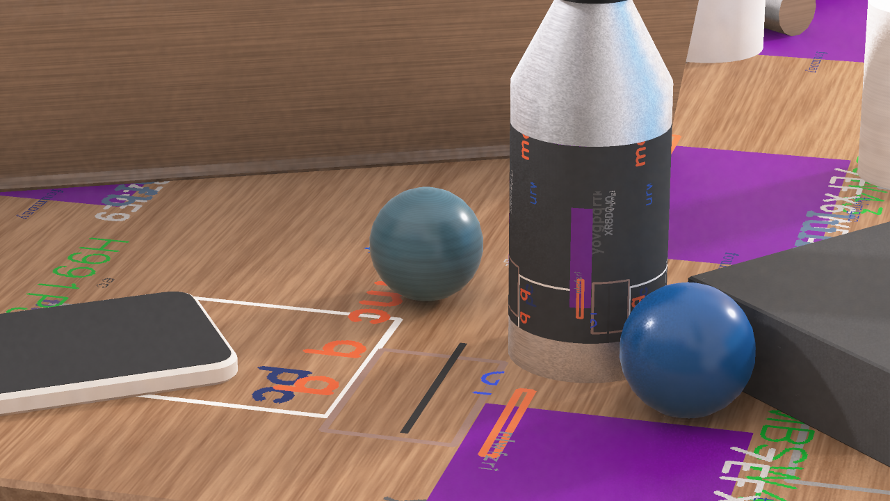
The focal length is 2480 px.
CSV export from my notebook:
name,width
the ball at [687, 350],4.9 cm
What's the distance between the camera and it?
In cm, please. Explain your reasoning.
Physical size ≈ 4.9 cm (as stated)
Edges: (619, 350), (755, 350)
Size in pixels = 755 - 619 = 136 px
Depth = focal length · physical size / size in pixels = 2480 · 4.9 / 136 = 89.4 cm
